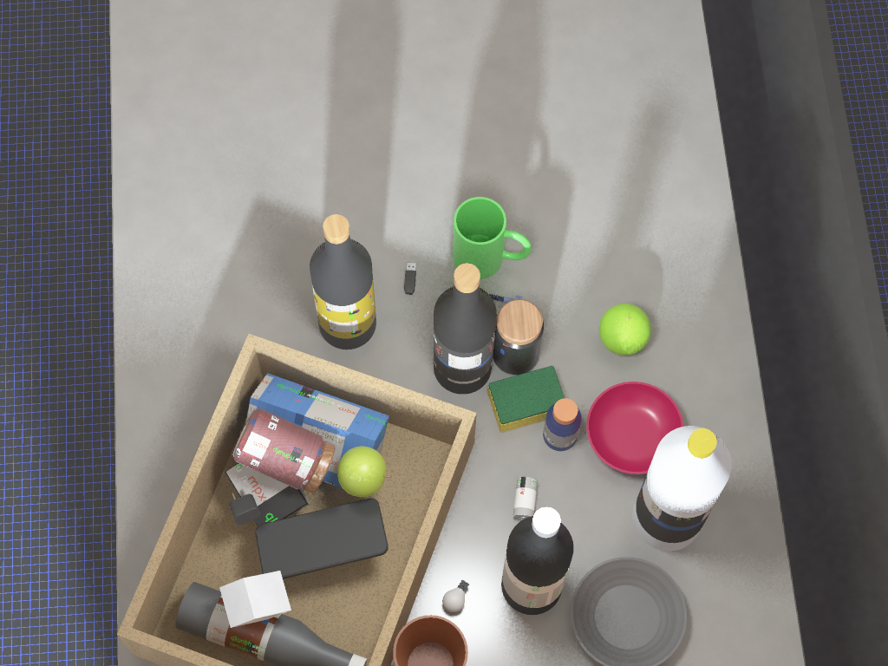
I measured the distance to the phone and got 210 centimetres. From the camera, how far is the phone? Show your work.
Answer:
Distance from the camera: about 210.0 cm (from the question)
There's nothing to calculate: the depth is 210.0 cm.
